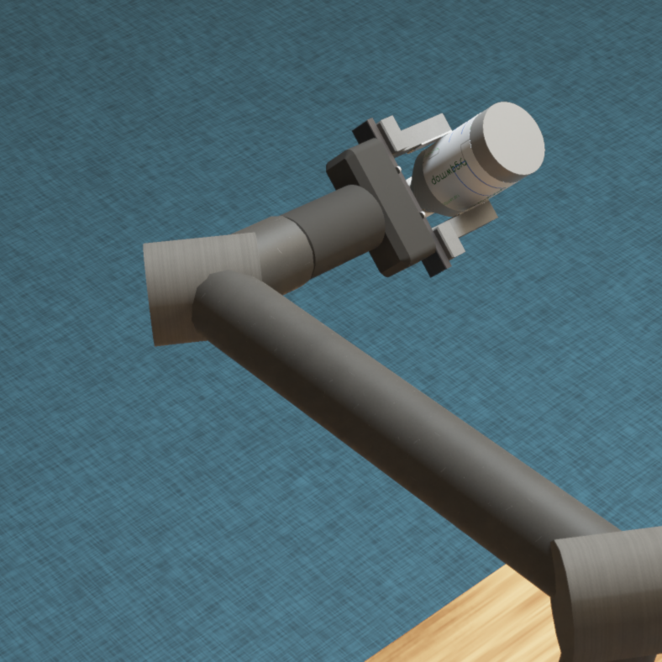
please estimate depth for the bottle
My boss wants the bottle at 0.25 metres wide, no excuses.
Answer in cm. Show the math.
Actual size ≈ 5.1 cm
Edge pixels: (456, 129), (495, 194)
Size in the image = sqrt((495 - 456)^2 + (194 - 129)^2) = 76 px
Focal length ≈ 1990 px
Distance from the camera = focal length * actual size / size in the image = 1990 * 5.1 / 76 = 133.5 cm
